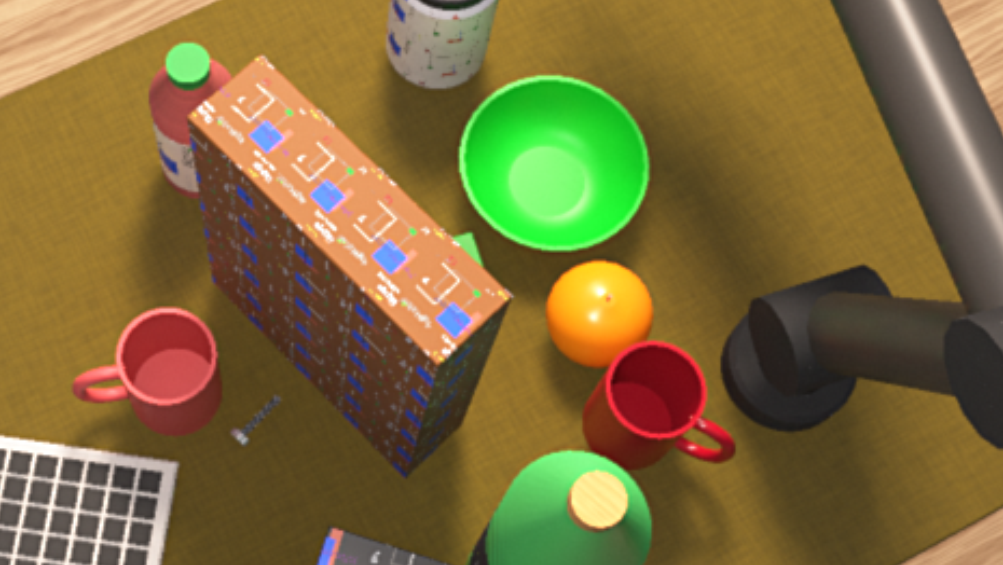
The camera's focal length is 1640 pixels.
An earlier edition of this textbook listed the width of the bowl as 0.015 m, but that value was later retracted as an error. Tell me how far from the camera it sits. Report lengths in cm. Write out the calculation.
Actual span: about 14.2 cm
Edge pixels: (470, 121), (638, 205)
Span in pixels = sqrt((638 - 470)^2 + (205 - 121)^2) = 188 px
Depth = focal length * actual span / span in pixels = 1640 * 14.2 / 188 = 123.9 cm
